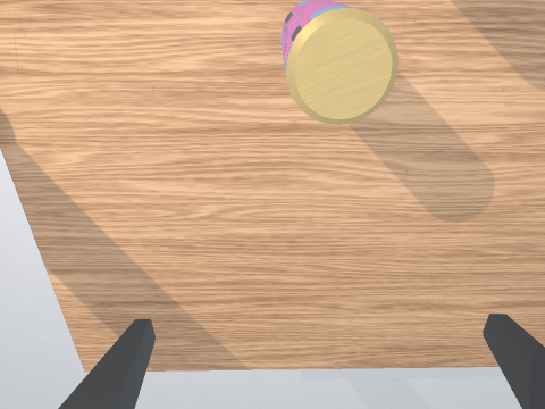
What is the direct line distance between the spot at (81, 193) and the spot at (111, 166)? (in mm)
About 44 millimetres.

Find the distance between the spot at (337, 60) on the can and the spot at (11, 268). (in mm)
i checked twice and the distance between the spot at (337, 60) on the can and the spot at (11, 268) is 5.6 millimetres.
It looks closer to 1539 millimetres, so I'd double-check that 5.6 millimetres.

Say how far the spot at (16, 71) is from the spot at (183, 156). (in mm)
About 142 millimetres.

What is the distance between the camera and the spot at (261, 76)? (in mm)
About 310 millimetres.

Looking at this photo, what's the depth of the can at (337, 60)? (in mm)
About 176 millimetres.

